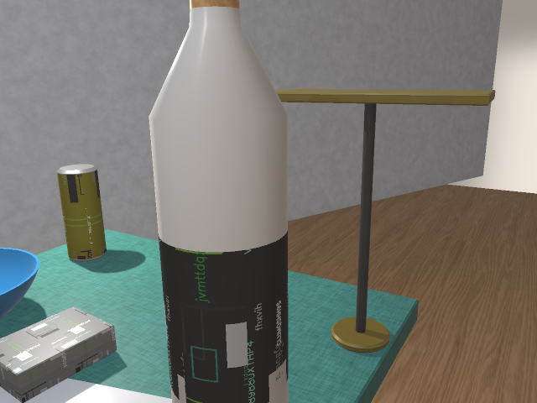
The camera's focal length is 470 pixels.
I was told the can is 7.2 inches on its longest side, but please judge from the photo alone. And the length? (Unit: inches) 5.4
